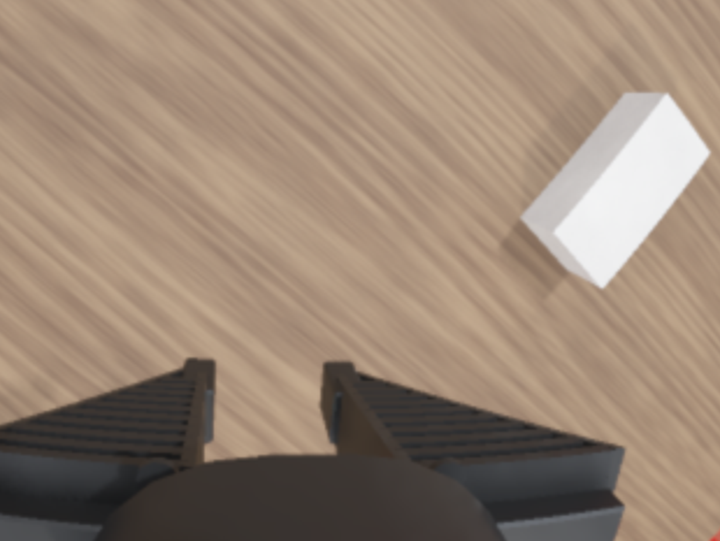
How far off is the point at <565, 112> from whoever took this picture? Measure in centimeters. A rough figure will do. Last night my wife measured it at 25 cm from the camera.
25 cm

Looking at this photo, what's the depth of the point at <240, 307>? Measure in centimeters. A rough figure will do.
24 cm

